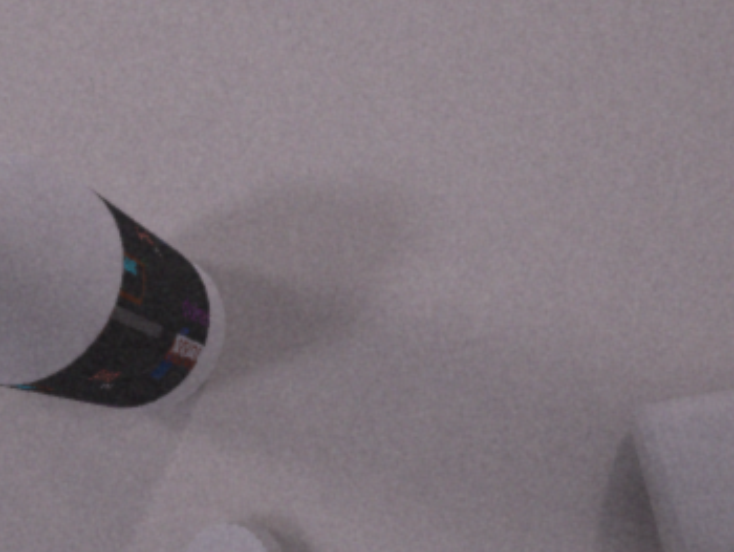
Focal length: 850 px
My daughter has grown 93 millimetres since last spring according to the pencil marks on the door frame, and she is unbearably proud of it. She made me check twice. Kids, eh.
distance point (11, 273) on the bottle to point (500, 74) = 169 millimetres.
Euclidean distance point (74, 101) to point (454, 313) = 154 millimetres.
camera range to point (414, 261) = 262 millimetres.
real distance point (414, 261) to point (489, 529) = 78 millimetres.
